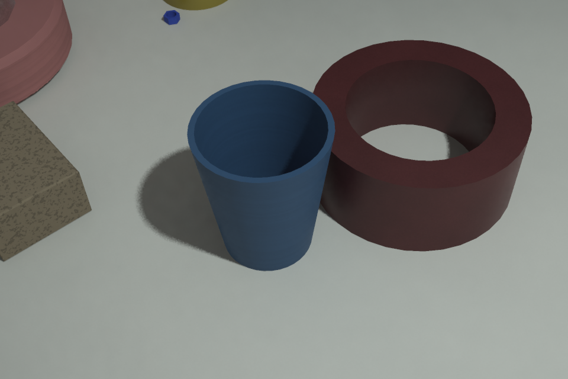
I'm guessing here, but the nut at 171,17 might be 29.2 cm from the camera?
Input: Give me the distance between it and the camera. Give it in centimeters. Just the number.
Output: 50.9
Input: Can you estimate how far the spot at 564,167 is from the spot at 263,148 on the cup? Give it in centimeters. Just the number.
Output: 17.1
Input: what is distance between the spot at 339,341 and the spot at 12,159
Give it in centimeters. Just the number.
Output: 19.1
